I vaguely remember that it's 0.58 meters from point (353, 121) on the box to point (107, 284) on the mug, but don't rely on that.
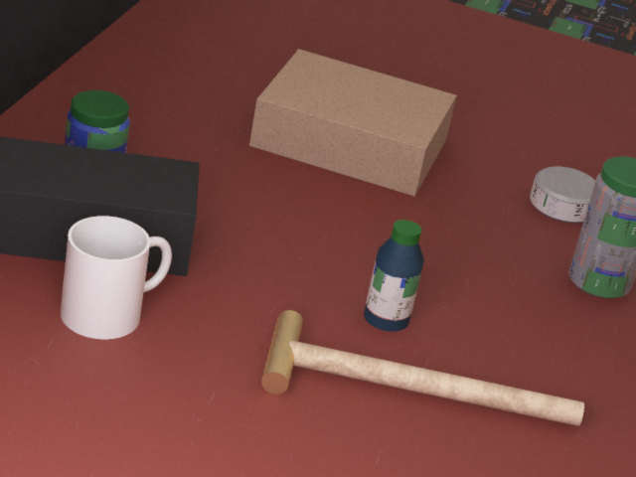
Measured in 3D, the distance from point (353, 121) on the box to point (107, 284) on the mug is 0.49 meters.
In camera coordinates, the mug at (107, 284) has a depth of 1.59 meters.
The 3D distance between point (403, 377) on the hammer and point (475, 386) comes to 0.07 meters.
